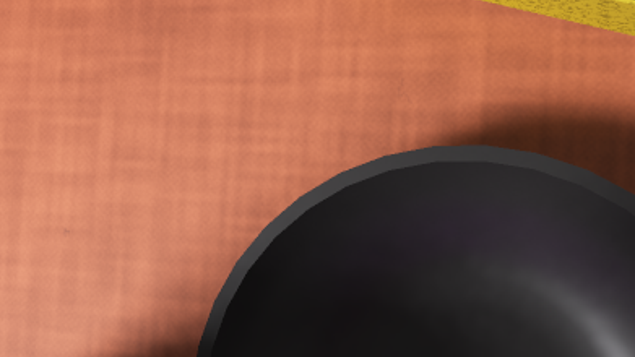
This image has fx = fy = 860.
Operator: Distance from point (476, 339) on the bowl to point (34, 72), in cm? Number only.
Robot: 12.7
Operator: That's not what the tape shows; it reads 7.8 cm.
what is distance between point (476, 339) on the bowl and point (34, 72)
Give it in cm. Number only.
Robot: 7.8
